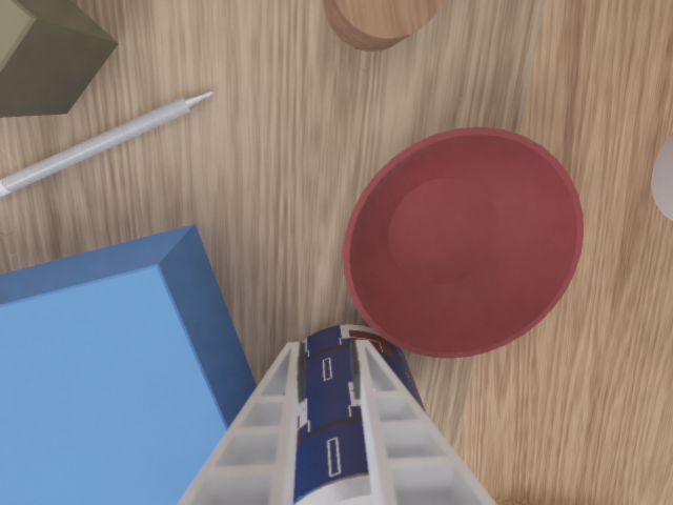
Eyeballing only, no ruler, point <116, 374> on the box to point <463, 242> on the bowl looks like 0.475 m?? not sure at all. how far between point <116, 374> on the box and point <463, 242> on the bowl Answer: ~0.175 m
